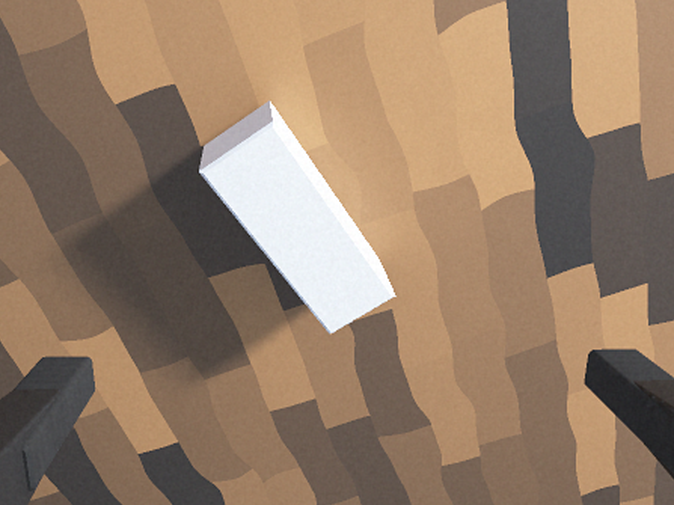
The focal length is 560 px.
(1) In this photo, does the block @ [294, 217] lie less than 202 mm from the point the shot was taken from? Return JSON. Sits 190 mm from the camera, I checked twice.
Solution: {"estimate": true}
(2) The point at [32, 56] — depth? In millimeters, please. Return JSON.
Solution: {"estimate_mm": 180}
